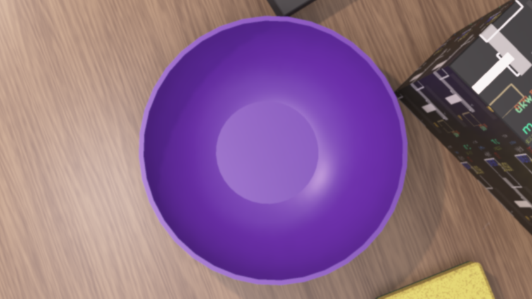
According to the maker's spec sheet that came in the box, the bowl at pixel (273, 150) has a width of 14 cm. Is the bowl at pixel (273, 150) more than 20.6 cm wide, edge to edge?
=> No.
